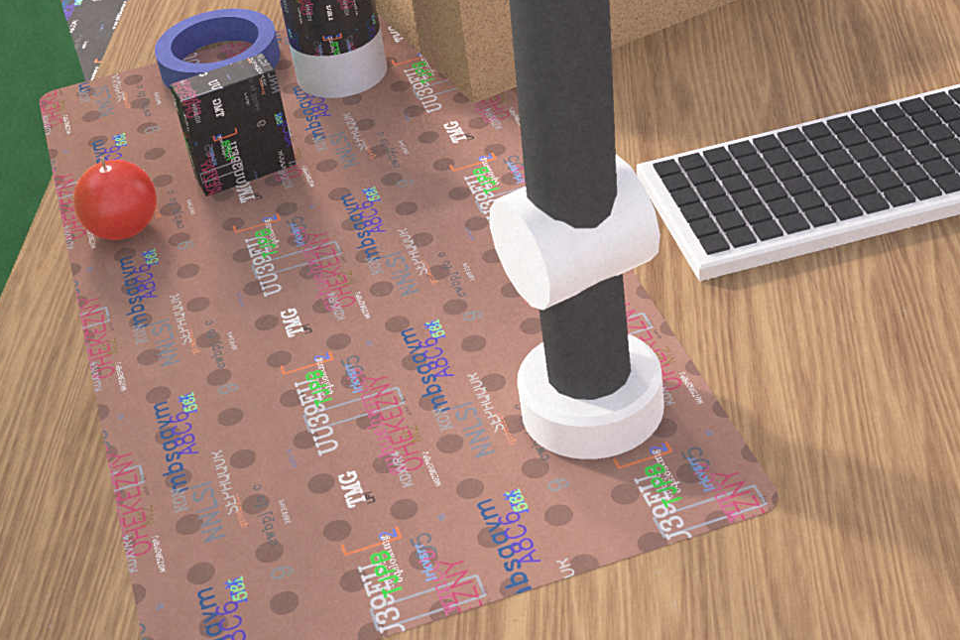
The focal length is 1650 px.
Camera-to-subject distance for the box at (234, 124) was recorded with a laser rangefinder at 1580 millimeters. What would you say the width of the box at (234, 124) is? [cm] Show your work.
Distance = 158.0 cm (as stated)
Edges: (186, 140), (283, 108)
Apparent span = sqrt((283 - 186)^2 + (140 - 108)^2) = 102 px
Actual span = distance * apparent span / focal length = 158.0 * 102 / 1650 = 9.8 cm
